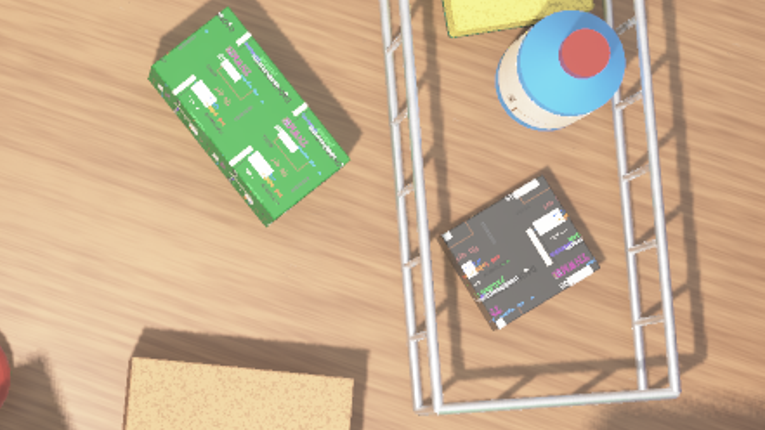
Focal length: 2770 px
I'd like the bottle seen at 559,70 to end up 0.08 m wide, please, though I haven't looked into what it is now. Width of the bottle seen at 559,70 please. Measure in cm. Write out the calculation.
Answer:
Depth ≈ 176.4 cm
Edge pixels: (531, 28), (588, 113)
Apparent span = √((588 − 531)² + (113 − 28)²) = 102 px
True span = depth × apparent span ÷ focal length = 176.4 × 102 ÷ 2770 = 6.5 cm
